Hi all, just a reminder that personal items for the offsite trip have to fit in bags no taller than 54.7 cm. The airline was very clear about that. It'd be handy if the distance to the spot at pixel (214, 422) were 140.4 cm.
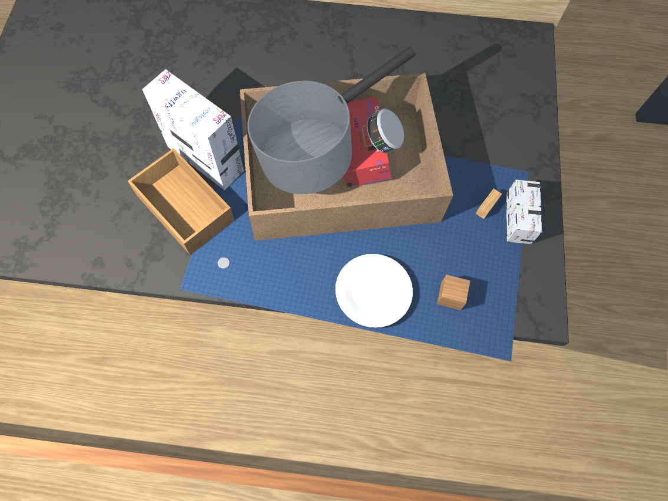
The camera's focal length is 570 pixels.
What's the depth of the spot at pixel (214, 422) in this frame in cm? 166.7
